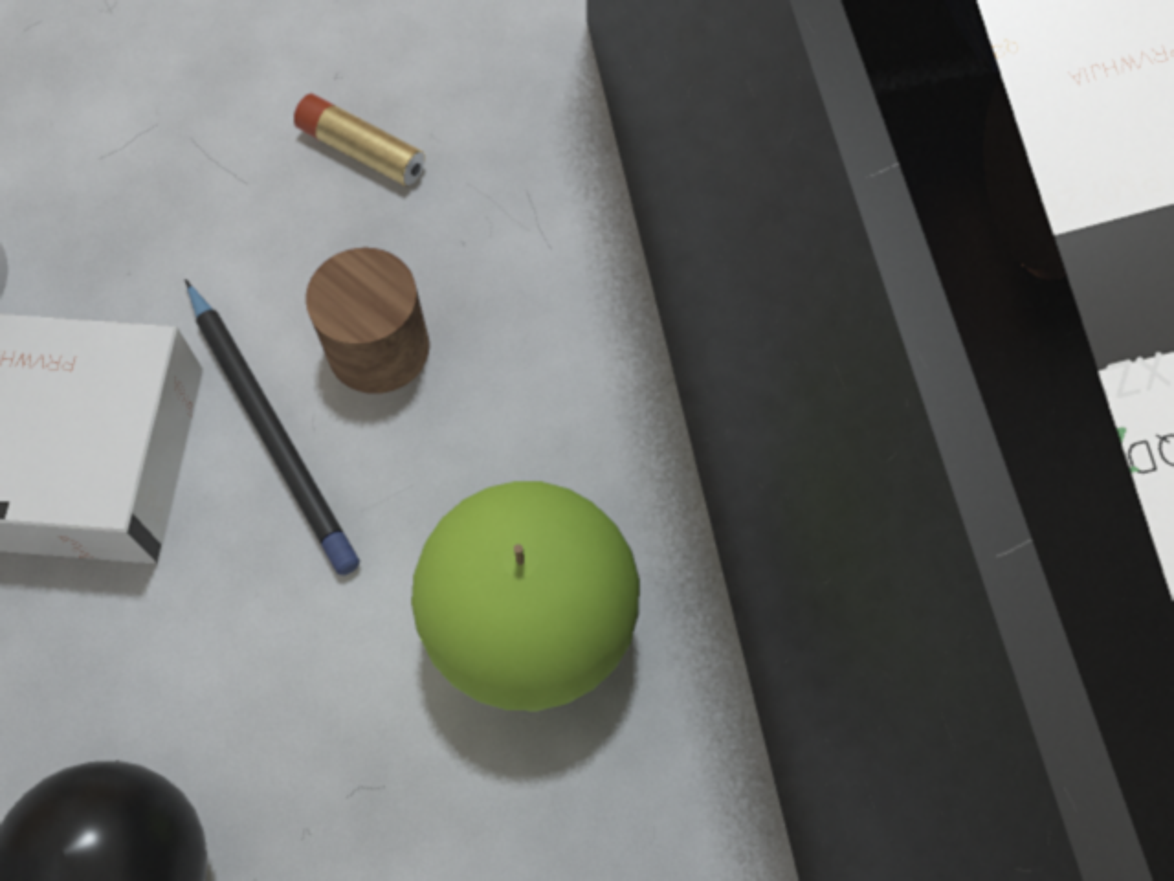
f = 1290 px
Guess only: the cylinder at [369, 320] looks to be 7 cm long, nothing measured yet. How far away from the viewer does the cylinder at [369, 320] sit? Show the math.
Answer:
Actual span ≈ 5.0 cm
Endpoints: (342, 251), (399, 388)
Span in the image = √((399 - 342)² + (388 - 251)²) = 148 px
Distance from the camera = focal length · actual span / span in the image = 1290 · 5.0 / 148 = 43.6 cm
